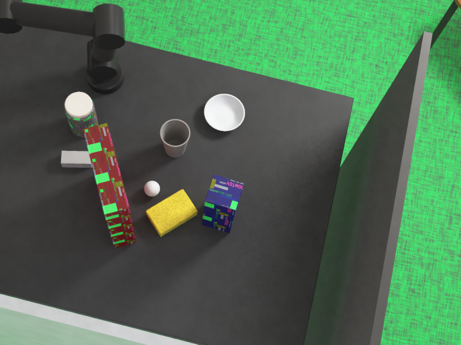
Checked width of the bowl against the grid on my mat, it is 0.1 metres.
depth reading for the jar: 1.69 metres.
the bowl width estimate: 0.1 metres.
